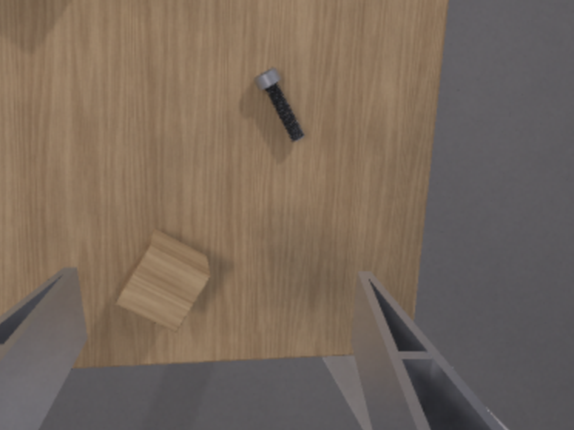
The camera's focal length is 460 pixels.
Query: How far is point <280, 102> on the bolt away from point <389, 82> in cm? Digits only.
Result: 6.3
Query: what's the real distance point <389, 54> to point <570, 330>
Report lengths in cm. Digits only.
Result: 158.6
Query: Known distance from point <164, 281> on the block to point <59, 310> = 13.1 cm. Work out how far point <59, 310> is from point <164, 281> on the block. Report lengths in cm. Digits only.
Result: 13.1
